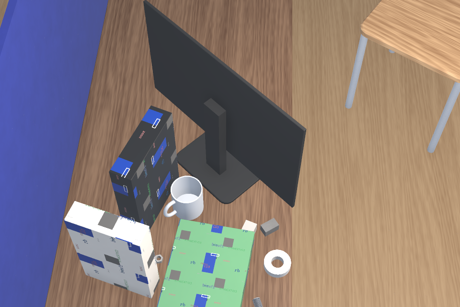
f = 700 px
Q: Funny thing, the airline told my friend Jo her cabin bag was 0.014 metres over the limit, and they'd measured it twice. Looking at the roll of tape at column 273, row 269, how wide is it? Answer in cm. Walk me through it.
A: Depth ~ 178.2 cm
Edge pixels: (263, 263), (290, 263)
Size in the image = 290 - 263 = 27 px
Actual size = depth * size in the image / focal length = 178.2 * 27 / 700 = 6.9 cm
